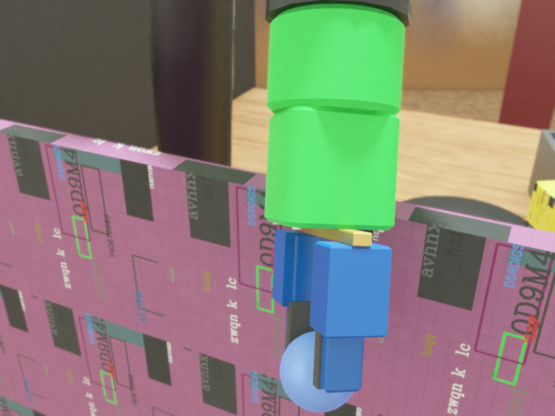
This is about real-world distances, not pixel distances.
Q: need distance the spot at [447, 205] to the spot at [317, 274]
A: 796 millimetres.
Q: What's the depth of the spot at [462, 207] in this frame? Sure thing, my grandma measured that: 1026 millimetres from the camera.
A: 1026 millimetres.
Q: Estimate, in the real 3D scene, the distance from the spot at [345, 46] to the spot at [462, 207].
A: 812 millimetres.
